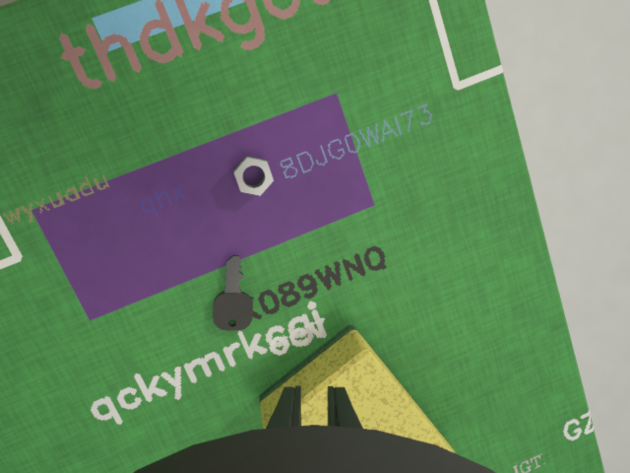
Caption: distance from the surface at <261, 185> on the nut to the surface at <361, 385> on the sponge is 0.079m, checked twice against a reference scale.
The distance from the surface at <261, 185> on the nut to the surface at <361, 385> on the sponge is 0.079m.
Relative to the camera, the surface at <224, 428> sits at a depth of 0.211m.
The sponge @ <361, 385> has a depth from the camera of 0.189m.
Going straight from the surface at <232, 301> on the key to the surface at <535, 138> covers 0.747m.
